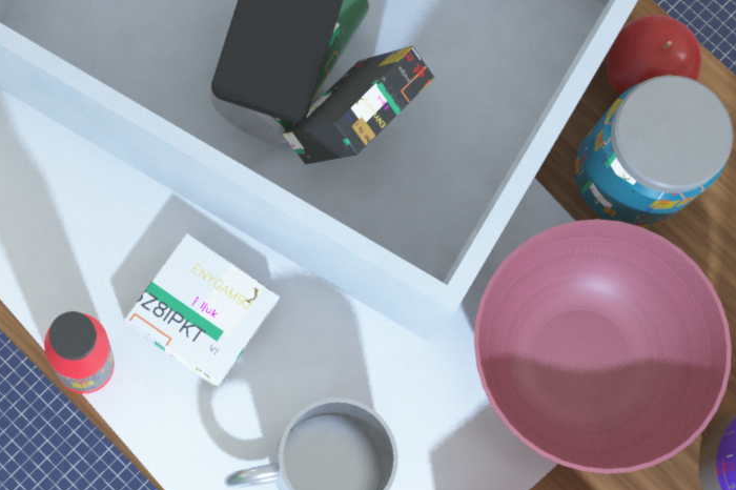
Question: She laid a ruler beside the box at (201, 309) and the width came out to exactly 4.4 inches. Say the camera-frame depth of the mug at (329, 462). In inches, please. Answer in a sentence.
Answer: The mug at (329, 462) sits 63.5 inches from the camera.

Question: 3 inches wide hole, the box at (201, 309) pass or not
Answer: No

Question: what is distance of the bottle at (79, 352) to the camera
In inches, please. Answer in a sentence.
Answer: The camera sees the bottle at (79, 352) at a depth of 57.3 inches.

